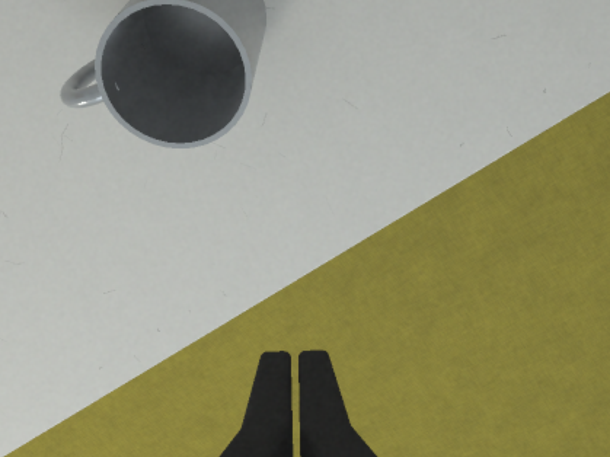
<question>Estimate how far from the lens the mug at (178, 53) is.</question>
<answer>Approx. 490 millimeters</answer>
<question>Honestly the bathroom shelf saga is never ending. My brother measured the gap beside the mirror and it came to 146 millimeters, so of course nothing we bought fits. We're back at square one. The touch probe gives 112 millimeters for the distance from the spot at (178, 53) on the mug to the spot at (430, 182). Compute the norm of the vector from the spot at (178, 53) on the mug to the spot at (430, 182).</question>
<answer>112 millimeters</answer>
